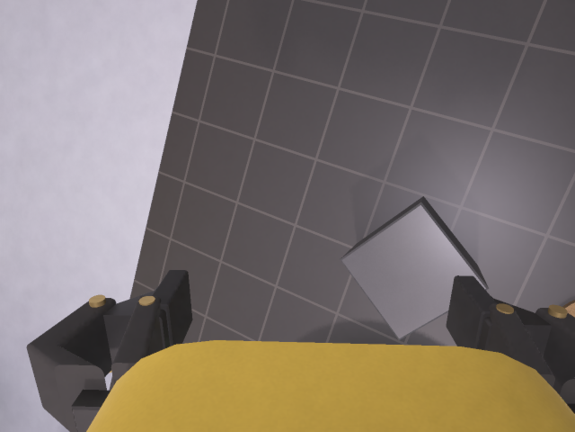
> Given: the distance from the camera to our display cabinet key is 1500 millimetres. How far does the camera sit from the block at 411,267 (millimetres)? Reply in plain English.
Close to 214 millimetres.
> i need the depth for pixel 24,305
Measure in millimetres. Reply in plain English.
I'd estimate 1396 millimetres.
